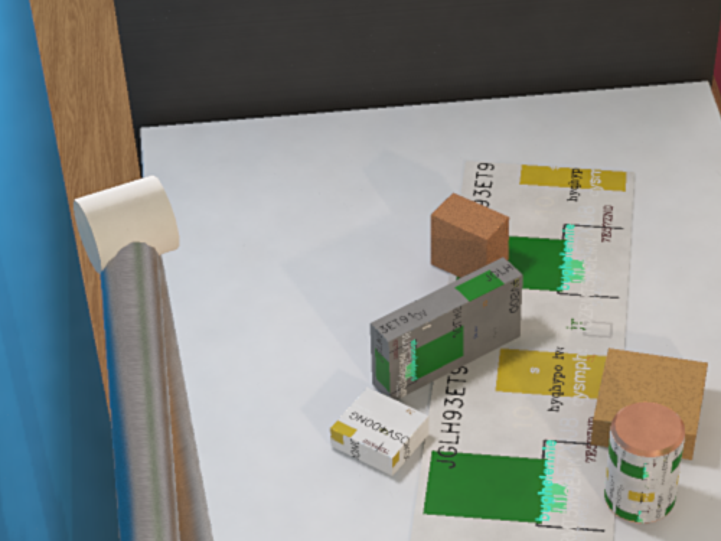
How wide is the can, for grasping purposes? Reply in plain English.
7 cm or so.
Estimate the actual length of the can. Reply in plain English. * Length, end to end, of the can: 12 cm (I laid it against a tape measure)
It's 12 cm long.
